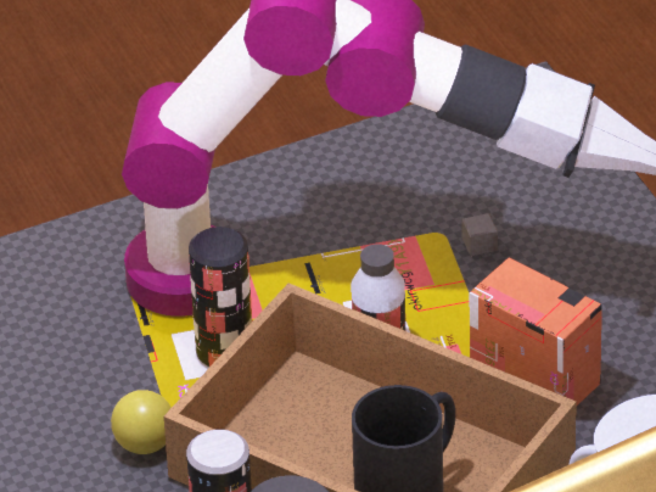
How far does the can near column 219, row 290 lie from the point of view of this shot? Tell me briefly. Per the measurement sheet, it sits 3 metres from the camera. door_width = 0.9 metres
3 metres, going by the figure you gave.
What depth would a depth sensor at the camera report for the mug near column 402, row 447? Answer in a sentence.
The camera is 2.86 metres from the mug near column 402, row 447.
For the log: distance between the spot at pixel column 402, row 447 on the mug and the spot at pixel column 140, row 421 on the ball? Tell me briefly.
0.21 metres
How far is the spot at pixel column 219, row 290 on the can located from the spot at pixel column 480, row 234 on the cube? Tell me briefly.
Straight line: 0.24 metres.
